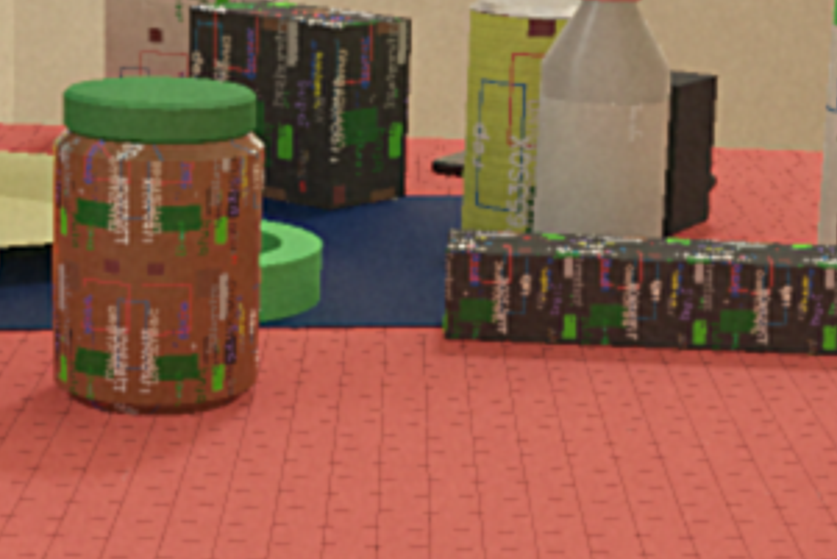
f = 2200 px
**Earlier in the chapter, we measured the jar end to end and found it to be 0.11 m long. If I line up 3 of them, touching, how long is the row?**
0.33 m.

